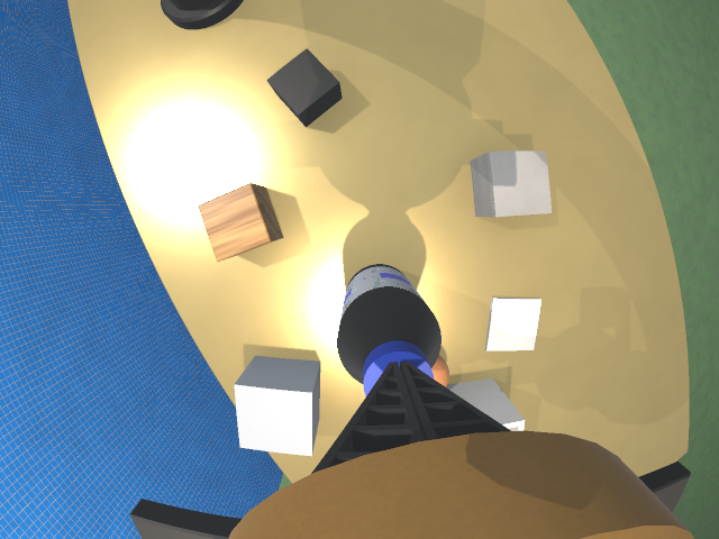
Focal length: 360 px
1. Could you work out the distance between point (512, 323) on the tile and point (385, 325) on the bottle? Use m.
About 0.188 m apart.
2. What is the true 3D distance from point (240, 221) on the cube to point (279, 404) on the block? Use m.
Somewhere around 0.141 m.
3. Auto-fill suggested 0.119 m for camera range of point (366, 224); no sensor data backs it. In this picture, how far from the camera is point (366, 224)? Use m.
Close to 0.299 m.
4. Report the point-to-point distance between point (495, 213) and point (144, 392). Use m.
0.689 m
